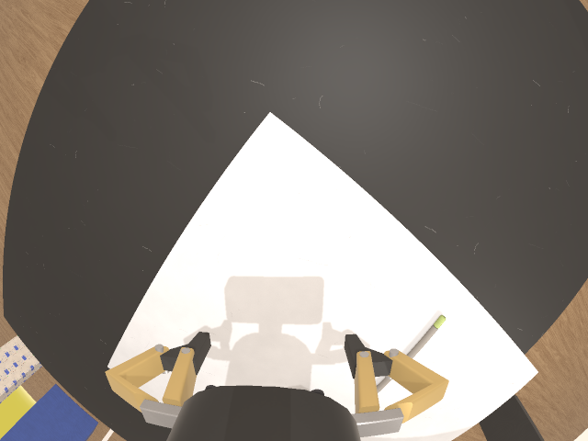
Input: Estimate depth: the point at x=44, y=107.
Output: 233 mm
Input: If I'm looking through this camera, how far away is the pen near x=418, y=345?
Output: 242 mm
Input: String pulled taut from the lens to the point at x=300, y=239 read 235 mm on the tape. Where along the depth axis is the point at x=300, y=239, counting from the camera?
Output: 235 mm
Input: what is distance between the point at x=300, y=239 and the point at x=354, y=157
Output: 81 mm
